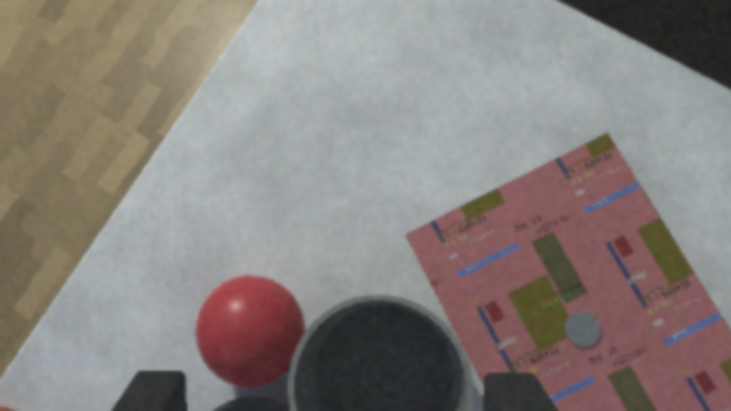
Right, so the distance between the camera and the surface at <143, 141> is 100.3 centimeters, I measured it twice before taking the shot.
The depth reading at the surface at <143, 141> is 100.3 centimeters.
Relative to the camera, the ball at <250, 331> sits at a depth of 31 centimeters.
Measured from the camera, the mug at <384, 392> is 34.9 centimeters away.
